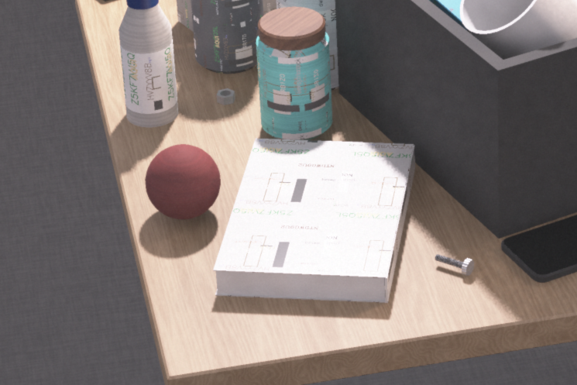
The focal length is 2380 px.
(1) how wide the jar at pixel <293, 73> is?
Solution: roughly 7 cm
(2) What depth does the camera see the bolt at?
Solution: roughly 203 cm
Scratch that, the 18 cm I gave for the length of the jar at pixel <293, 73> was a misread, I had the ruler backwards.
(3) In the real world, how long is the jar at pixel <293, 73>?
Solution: roughly 12 cm
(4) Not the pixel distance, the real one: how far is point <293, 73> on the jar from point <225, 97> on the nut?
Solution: roughly 13 cm
